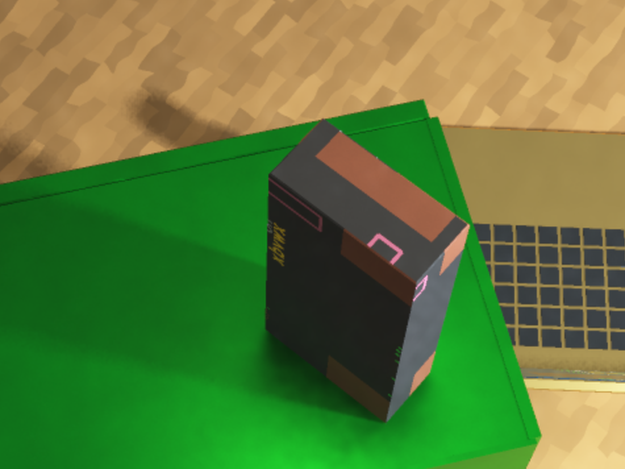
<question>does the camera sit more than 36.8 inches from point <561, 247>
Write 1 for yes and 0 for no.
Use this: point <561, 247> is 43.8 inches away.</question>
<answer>1</answer>
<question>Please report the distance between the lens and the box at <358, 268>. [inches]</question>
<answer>~24.3 inches</answer>
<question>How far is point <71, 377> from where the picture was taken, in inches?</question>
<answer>~28.7 inches</answer>
